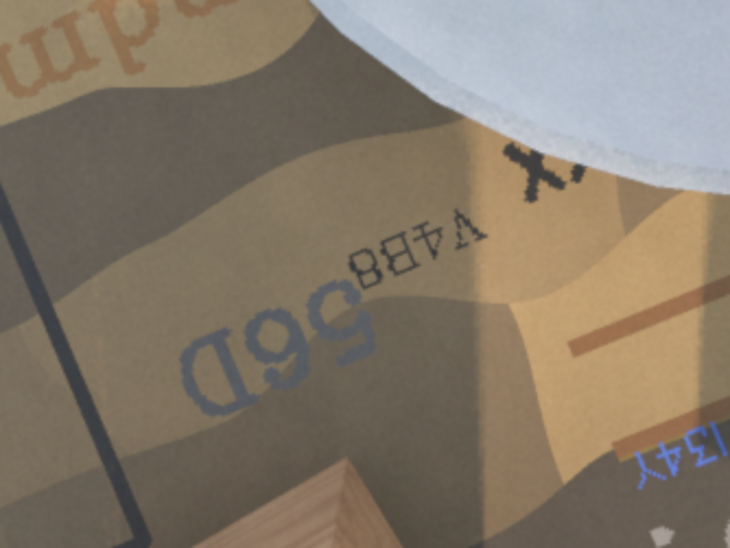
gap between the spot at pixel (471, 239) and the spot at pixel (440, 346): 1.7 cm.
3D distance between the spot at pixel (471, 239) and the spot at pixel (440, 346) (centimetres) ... 1.7
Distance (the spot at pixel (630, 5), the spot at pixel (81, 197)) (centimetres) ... 8.6
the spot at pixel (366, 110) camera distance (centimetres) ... 13.1
